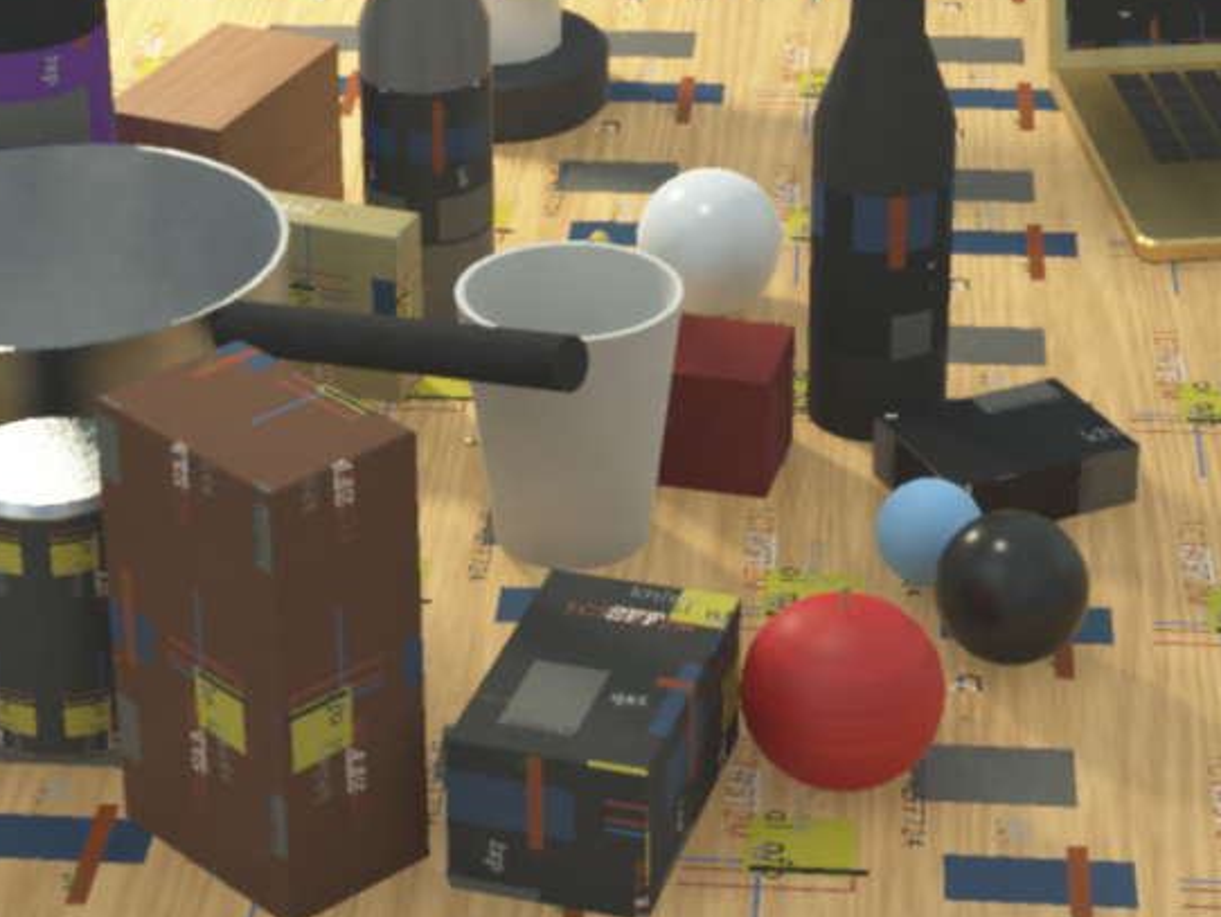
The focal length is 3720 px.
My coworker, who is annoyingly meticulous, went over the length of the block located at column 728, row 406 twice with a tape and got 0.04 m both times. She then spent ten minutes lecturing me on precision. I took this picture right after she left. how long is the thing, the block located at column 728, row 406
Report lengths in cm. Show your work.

True size = 4.0 cm (your figure)
No estimate is needed, so the answer is 4.0 cm.
